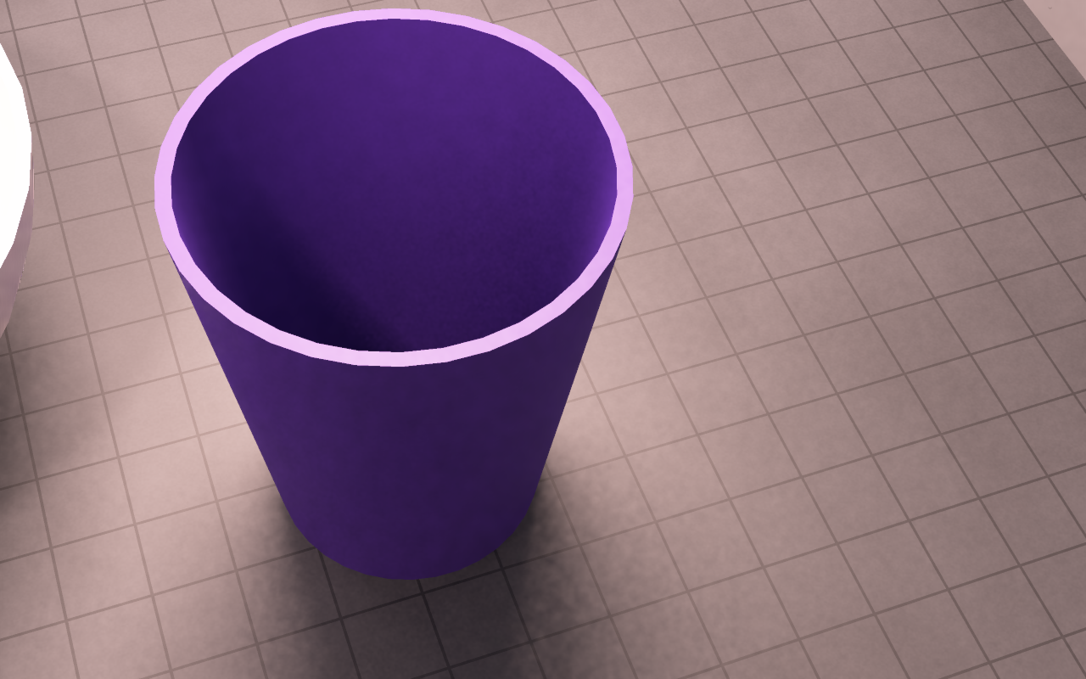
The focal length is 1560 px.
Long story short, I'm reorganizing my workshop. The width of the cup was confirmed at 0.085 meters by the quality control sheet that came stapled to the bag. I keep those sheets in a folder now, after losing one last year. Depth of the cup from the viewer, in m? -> 0.362 meters from the camera.
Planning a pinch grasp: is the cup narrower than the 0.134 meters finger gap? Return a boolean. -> True
